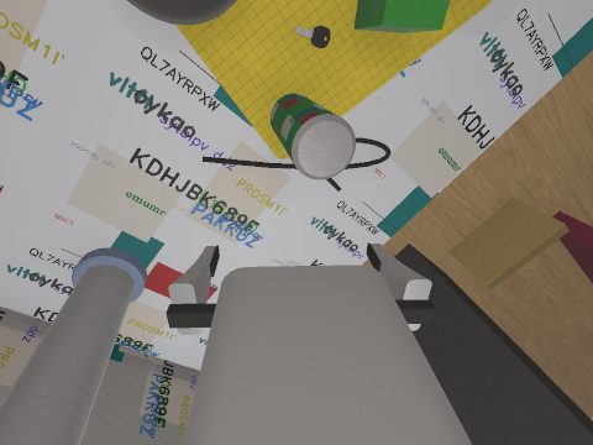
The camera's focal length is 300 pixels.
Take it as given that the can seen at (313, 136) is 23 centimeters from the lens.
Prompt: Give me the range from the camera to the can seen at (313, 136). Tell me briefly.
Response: That's 23 centimeters.

